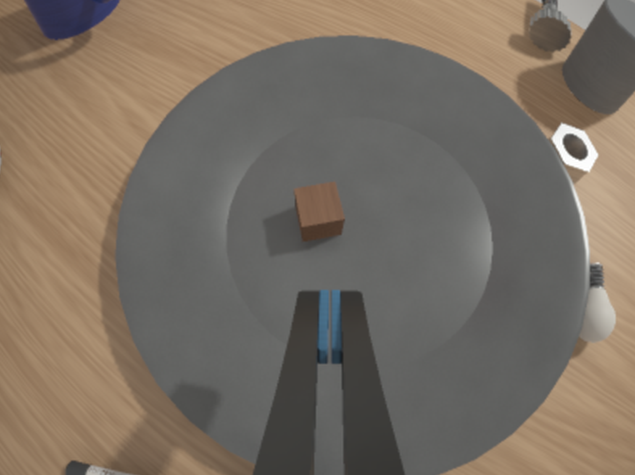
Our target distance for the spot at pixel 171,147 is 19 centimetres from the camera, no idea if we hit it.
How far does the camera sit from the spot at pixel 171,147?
16.9 centimetres
